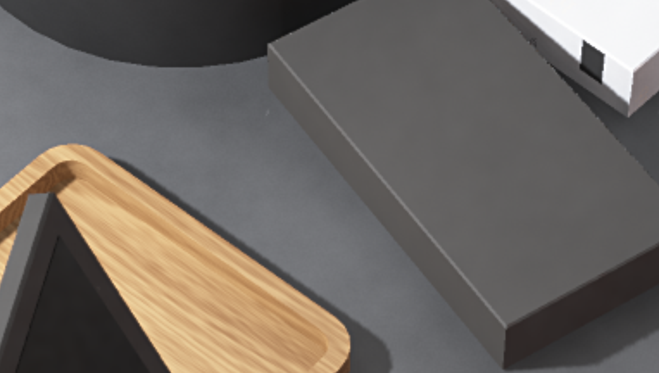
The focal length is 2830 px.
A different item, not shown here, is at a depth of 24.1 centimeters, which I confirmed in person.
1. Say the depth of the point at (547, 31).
107.8 centimeters
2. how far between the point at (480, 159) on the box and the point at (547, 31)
7.6 centimeters
